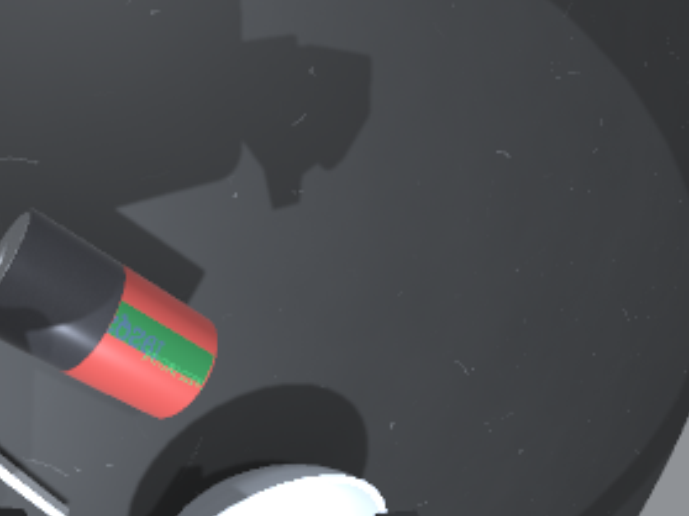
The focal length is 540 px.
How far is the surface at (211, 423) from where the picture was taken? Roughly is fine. 18 centimetres
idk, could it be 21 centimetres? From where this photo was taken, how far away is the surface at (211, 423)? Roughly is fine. 18 centimetres
